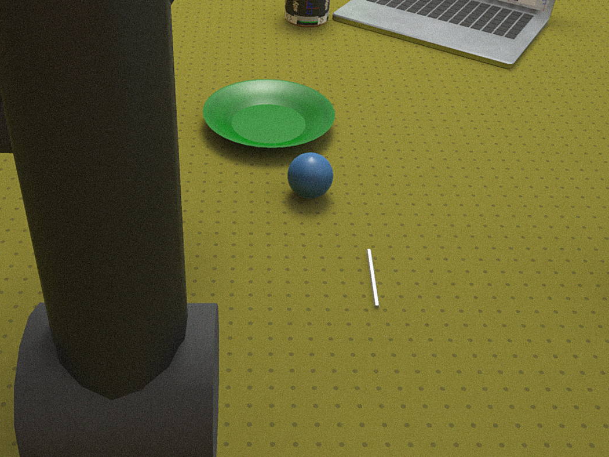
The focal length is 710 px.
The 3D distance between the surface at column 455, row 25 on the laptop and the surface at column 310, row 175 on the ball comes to 0.544 m.
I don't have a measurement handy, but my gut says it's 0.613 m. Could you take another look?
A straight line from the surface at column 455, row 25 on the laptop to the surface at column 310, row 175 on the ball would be 0.544 m long.
